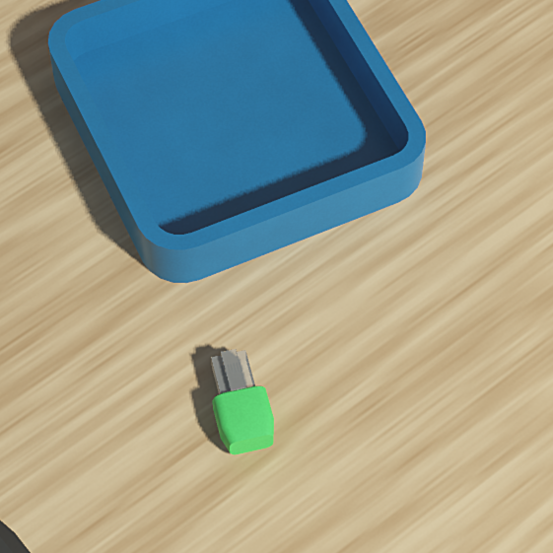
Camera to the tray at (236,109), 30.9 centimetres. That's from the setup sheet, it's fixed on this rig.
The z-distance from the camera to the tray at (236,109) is 30.9 centimetres.
